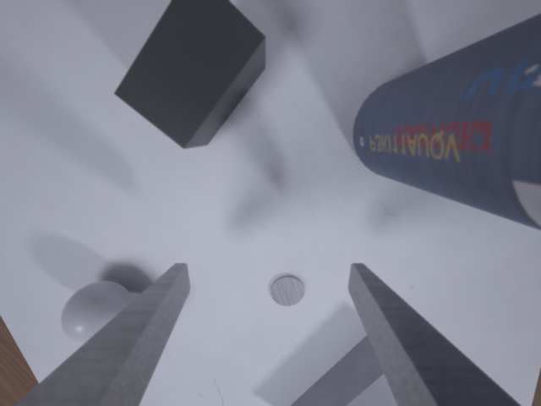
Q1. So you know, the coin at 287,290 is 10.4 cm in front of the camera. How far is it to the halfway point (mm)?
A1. 52

